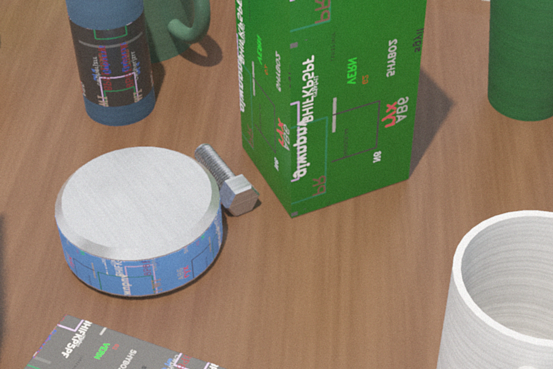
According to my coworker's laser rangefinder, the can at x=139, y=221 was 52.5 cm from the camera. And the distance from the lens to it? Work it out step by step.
Distance from the camera ≈ 52.5 cm (from the question)
There's nothing to calculate: the depth is 52.5 cm.
